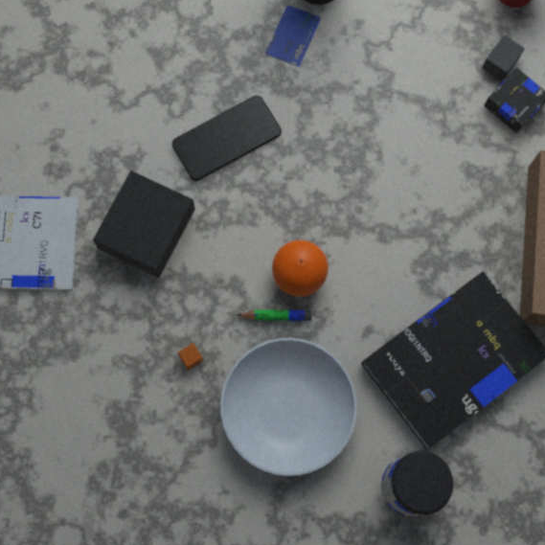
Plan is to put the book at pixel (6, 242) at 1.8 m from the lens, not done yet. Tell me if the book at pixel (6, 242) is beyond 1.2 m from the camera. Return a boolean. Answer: true
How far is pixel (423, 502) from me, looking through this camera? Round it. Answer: about 1.3 m
